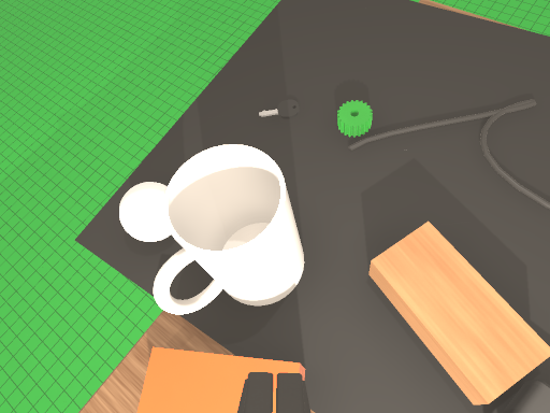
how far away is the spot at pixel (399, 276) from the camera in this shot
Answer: 11 inches
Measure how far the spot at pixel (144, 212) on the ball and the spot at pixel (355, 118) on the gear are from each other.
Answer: 7.9 inches
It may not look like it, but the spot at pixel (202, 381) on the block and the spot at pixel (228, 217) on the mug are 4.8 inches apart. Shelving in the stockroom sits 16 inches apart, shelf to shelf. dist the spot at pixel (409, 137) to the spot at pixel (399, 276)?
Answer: 5.8 inches
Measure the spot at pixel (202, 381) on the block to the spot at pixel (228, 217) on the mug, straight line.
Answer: 4.8 inches
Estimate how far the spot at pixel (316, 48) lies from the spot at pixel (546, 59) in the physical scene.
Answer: 8.8 inches
